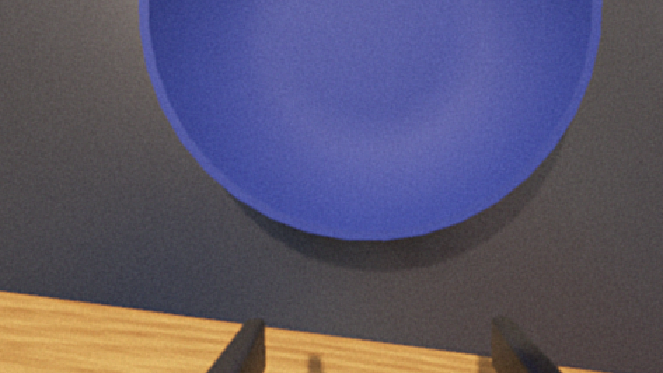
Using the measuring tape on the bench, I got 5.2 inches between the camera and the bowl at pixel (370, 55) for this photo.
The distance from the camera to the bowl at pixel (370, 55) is 5.2 inches.
